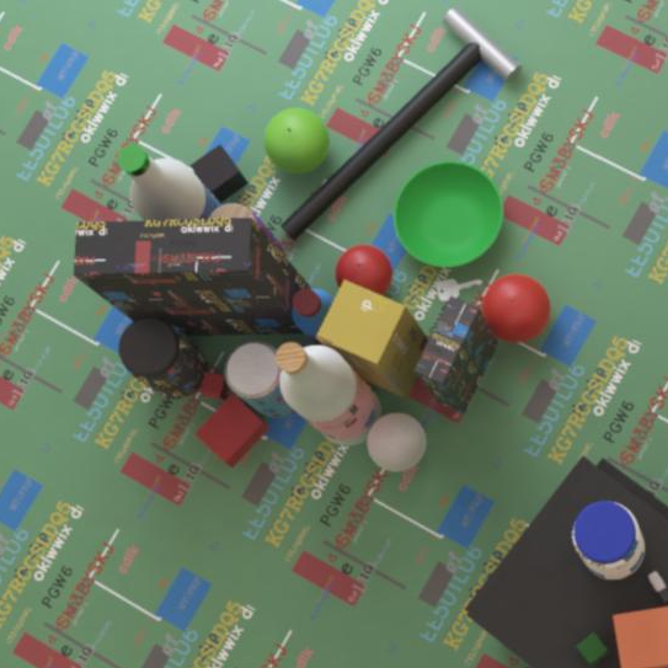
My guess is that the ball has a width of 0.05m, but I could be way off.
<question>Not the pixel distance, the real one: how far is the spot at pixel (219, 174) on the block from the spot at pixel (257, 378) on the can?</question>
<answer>Around 0.29m.</answer>
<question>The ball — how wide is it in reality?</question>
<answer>Around 0.06m.</answer>
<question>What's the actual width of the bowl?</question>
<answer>Around 0.13m.</answer>
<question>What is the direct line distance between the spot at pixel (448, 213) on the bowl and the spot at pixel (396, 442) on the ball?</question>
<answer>Around 0.29m.</answer>
